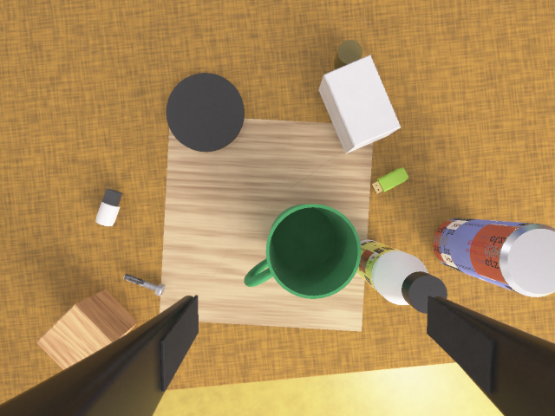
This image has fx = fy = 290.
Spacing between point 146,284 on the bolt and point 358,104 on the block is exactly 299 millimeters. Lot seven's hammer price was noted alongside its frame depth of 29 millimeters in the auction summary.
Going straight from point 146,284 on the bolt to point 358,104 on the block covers 299 millimeters.
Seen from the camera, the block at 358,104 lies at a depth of 291 millimeters.
